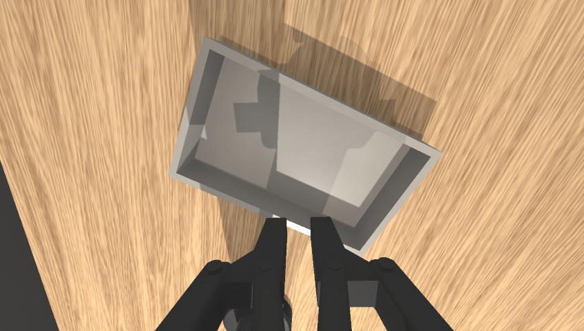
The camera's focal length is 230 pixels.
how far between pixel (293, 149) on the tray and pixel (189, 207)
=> around 0.136 meters
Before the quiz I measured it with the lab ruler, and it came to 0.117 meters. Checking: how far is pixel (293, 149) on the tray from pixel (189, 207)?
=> 0.117 meters
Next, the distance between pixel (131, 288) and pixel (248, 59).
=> around 0.294 meters
